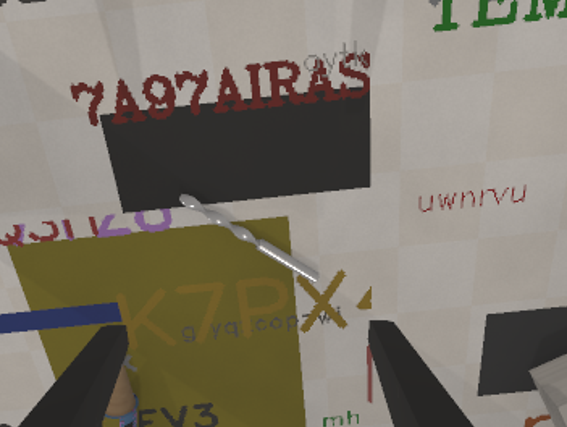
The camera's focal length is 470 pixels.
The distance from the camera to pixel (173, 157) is 0.144 metres.
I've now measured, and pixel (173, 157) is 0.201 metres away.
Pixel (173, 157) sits 0.201 metres from the camera.
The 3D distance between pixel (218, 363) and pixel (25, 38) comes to 0.172 metres.
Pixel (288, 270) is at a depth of 0.226 metres.
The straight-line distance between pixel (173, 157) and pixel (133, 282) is 0.065 metres.
